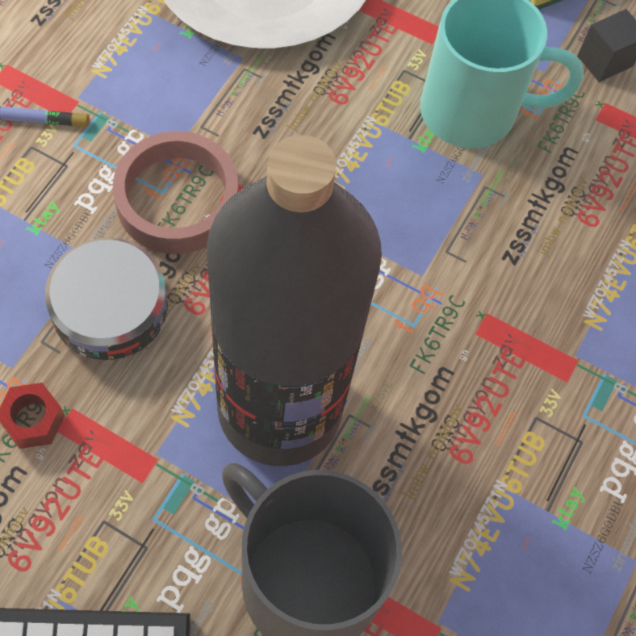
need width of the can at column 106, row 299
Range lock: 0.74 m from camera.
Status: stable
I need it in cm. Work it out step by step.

Distance = 74.0 cm (from the question)
Endpoints: (51, 317), (164, 280)
Apparent size = sqrt((164 - 51)^2 + (317 - 280)^2) = 119 px
Focal length: about 1060 px
True size = distance * apparent size / focal length = 74.0 * 119 / 1060 = 8.3 cm
